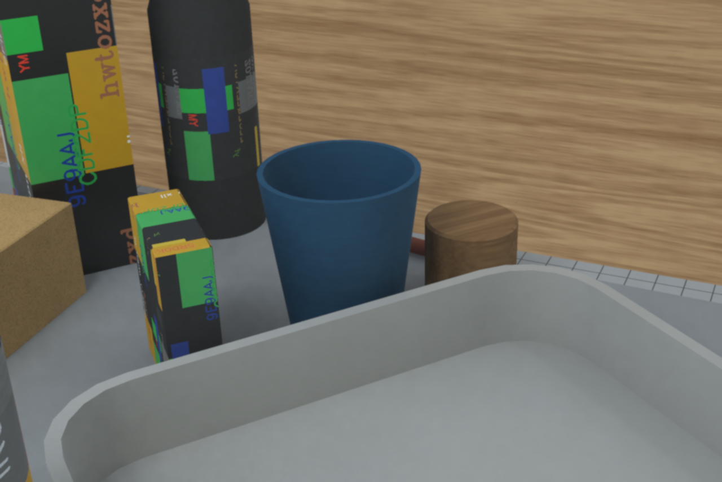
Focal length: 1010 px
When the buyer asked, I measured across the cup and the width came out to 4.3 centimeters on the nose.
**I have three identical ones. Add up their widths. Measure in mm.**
129 mm

